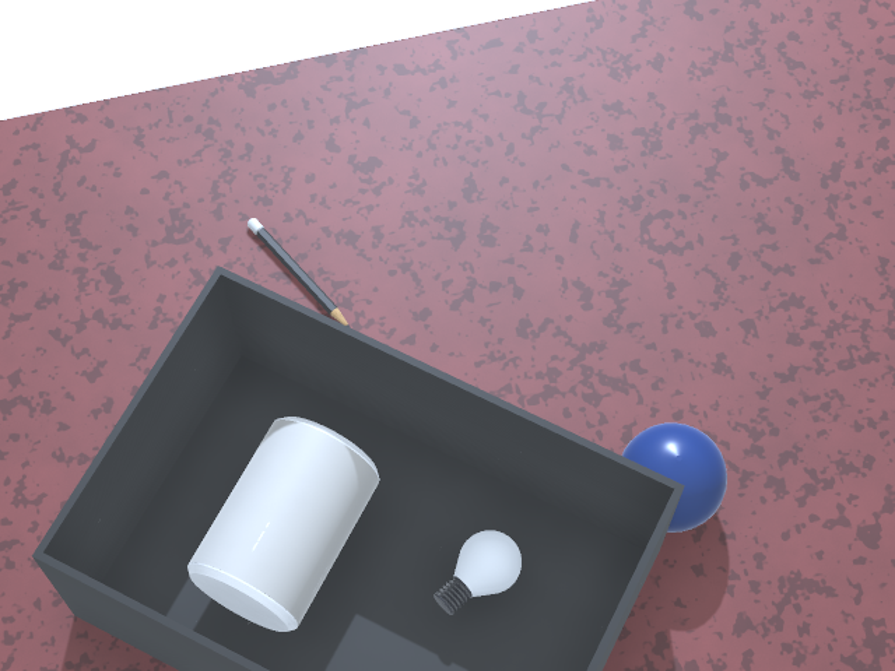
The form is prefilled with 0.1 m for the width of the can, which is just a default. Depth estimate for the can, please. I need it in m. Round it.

0.98 m

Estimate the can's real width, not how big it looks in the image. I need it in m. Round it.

0.07 m

